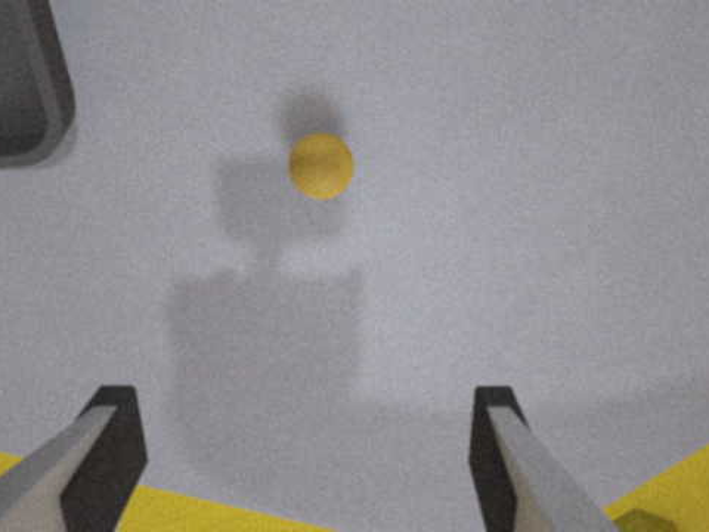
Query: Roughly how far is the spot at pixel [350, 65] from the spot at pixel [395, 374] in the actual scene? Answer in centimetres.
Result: Roughly 26.6 cm.
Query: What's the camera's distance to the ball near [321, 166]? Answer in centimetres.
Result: Roughly 30.8 cm.
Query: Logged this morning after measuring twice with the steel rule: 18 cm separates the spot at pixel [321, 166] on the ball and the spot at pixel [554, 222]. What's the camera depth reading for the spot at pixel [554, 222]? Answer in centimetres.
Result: Roughly 39.1 cm.
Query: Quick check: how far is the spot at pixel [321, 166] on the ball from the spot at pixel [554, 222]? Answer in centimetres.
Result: 18 cm.
